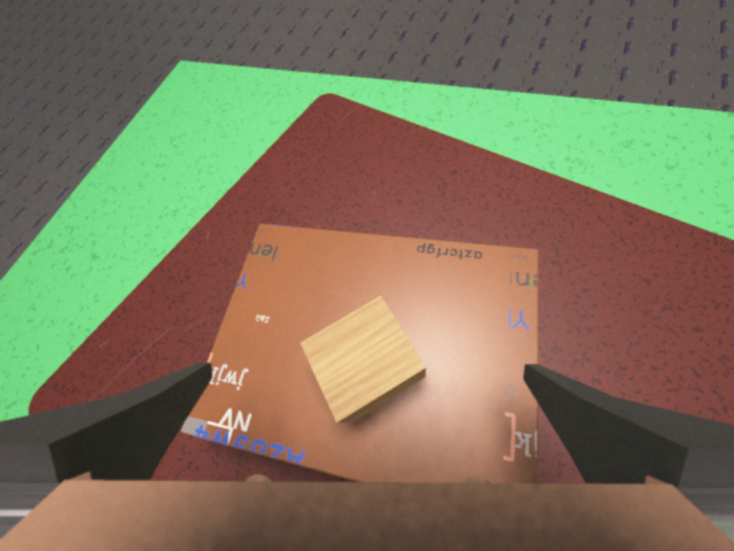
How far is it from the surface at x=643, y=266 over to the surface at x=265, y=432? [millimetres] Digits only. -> 245
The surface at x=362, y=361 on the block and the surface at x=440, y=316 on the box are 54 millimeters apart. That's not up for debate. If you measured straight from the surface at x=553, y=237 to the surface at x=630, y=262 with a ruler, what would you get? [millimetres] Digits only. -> 45
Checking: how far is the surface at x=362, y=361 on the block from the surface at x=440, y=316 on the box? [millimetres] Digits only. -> 54
